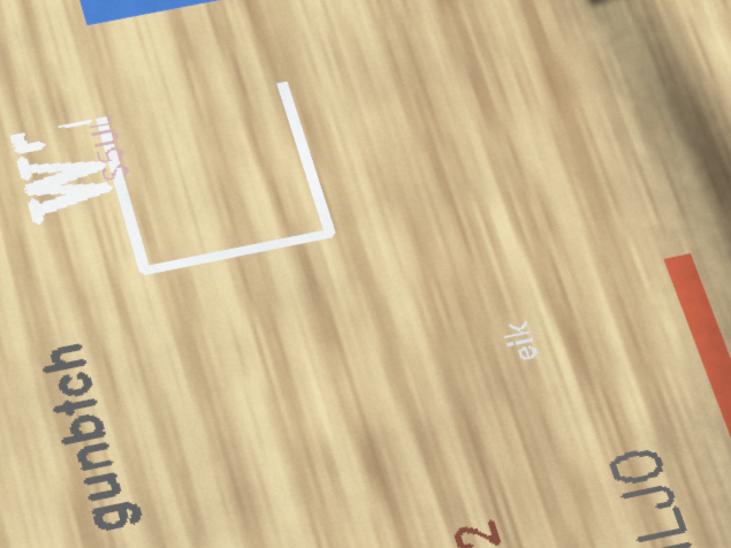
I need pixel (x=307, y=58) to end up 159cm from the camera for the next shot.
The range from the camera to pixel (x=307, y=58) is 139cm.
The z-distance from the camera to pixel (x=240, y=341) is 133cm.
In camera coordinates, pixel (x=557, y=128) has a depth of 138cm.
